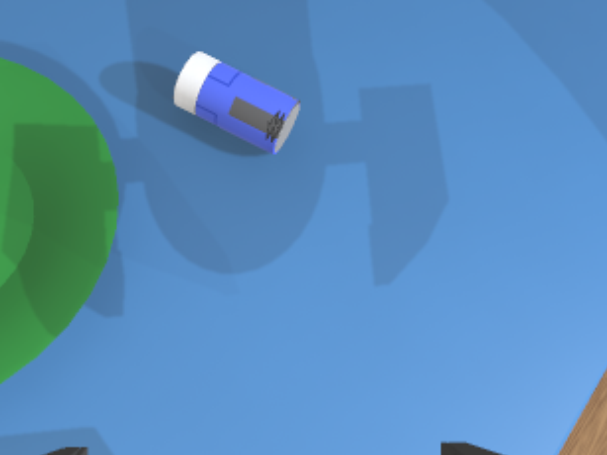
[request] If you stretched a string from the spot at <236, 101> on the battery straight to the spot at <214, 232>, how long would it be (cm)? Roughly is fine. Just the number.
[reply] 6
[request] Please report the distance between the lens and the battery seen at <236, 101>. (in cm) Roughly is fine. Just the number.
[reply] 24
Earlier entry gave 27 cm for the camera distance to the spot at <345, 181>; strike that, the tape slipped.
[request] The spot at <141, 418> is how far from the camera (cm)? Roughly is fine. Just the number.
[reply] 20
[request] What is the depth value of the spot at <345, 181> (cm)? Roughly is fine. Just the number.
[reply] 26
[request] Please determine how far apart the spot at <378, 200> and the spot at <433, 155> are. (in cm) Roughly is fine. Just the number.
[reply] 4
